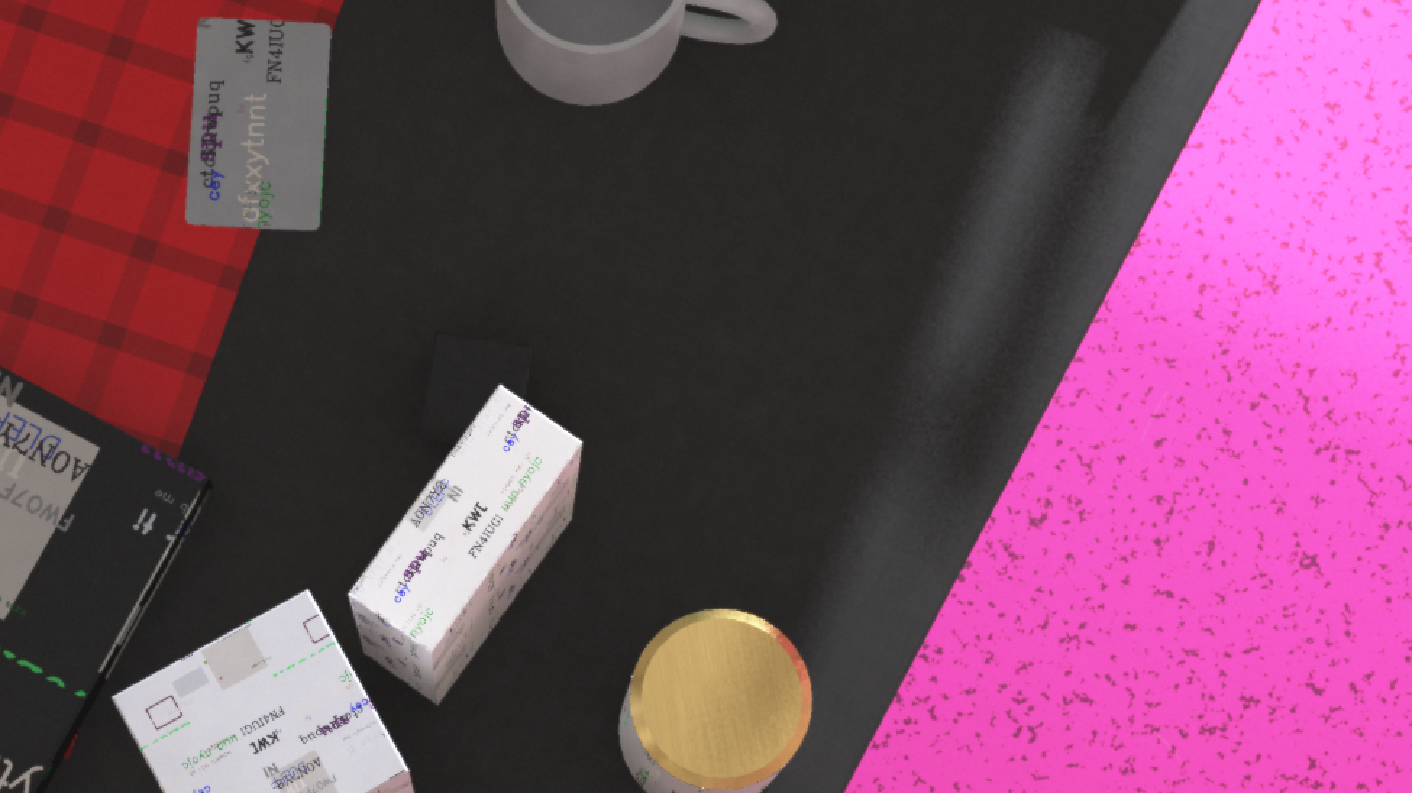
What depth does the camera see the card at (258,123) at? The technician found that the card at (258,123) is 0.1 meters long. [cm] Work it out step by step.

Actual size = 10.0 cm (as stated)
Edges: (252, 228), (264, 20)
Apparent size = sqrt((264 - 252)^2 + (228 - 20)^2) = 208 px
Focal length: about 3780 px
Depth = focal length * actual size / apparent size = 3780 * 10.0 / 208 = 181.7 cm
